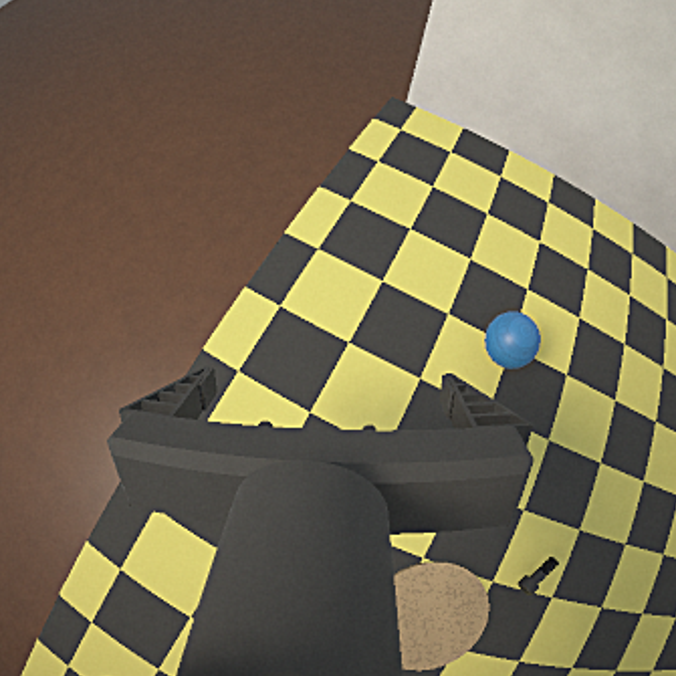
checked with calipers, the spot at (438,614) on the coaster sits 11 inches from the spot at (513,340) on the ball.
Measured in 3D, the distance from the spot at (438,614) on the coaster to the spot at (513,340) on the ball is 11 inches.
